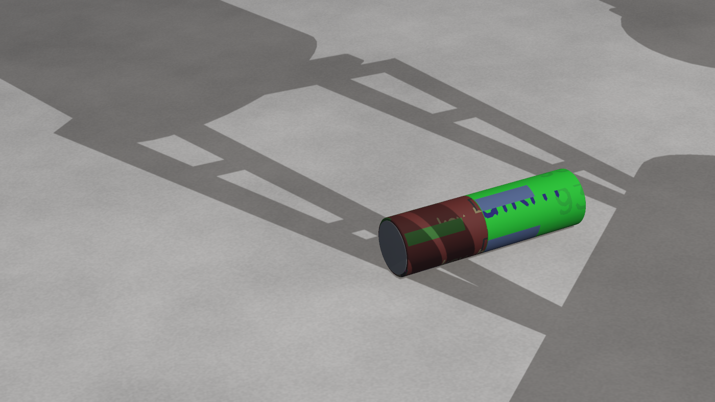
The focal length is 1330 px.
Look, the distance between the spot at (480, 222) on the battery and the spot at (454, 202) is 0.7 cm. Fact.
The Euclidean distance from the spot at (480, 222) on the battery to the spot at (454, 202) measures 0.7 cm.
